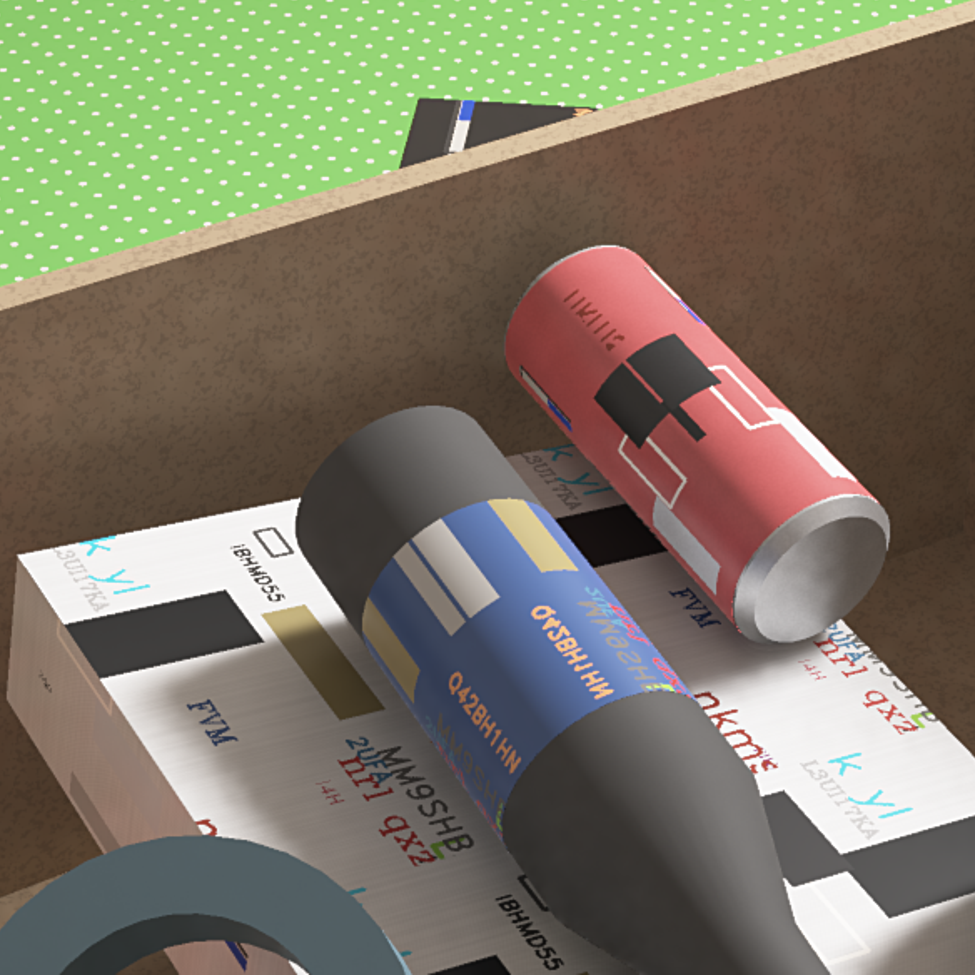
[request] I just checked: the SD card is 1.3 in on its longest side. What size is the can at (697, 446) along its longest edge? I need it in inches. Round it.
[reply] 5 in
